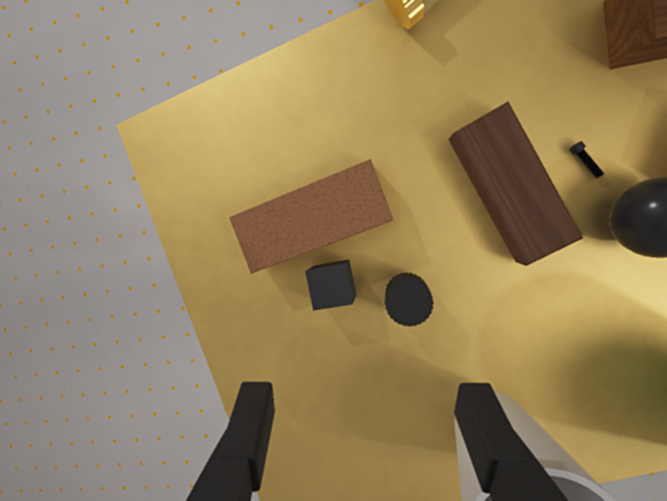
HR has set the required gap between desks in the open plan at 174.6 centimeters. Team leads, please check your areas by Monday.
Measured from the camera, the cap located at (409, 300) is 21.1 centimeters away.
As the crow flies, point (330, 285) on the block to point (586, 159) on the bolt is 16.5 centimeters.
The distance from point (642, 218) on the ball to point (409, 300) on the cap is 12.3 centimeters.
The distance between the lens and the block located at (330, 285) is 22 centimeters.
